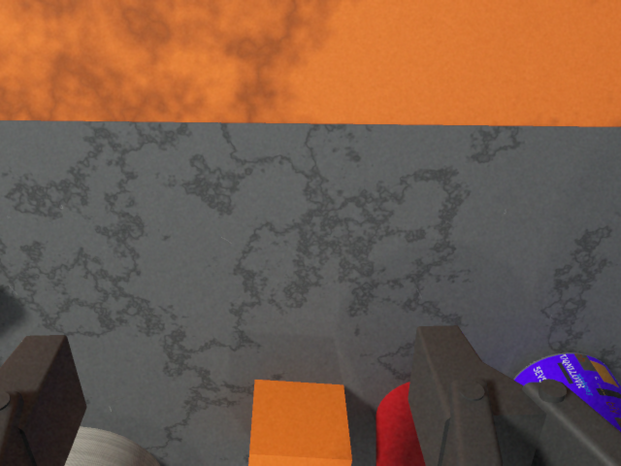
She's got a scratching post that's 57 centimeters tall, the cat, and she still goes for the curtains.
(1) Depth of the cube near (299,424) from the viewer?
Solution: It's about 27.1 centimeters away.
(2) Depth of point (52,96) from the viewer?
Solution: Close to 21.7 centimeters.
